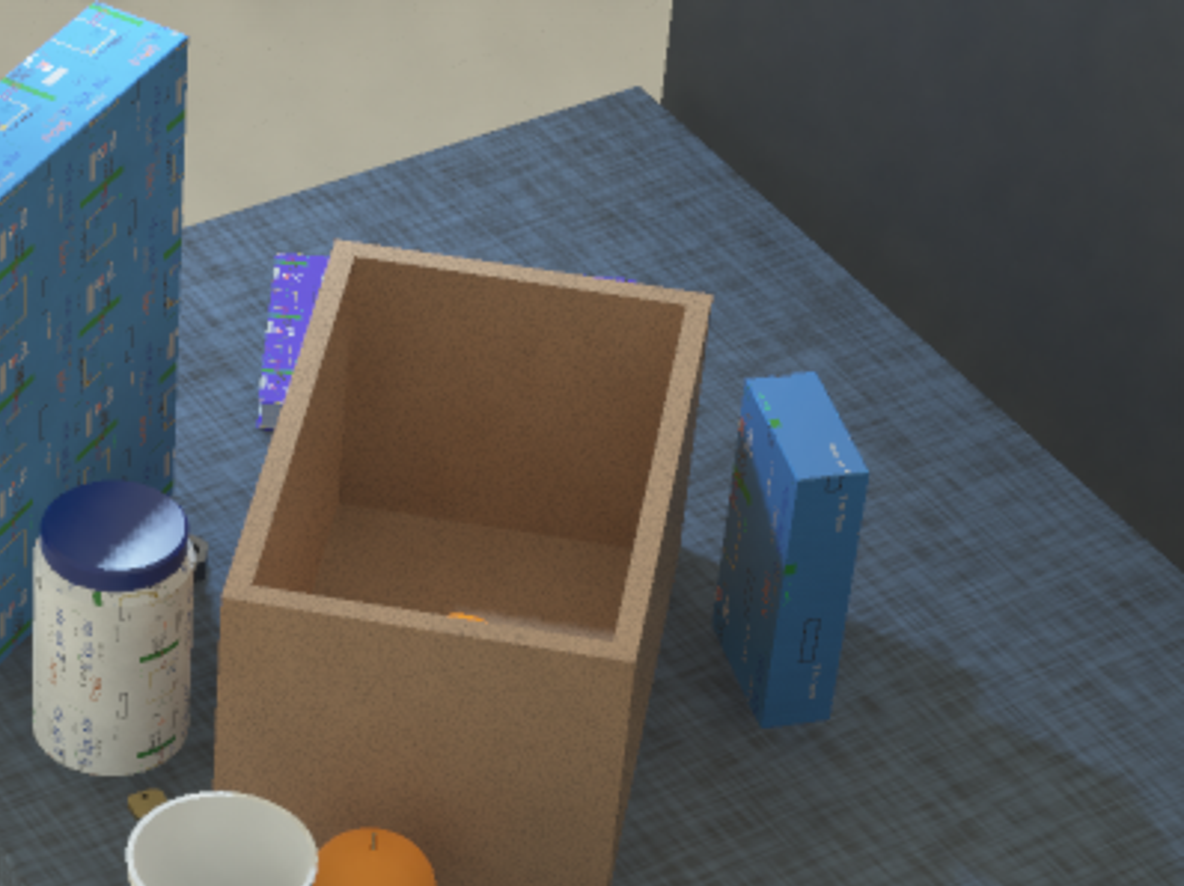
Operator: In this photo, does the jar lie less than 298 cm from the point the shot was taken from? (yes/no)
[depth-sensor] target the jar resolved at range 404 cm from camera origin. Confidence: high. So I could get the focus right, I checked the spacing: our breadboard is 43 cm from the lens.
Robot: No.
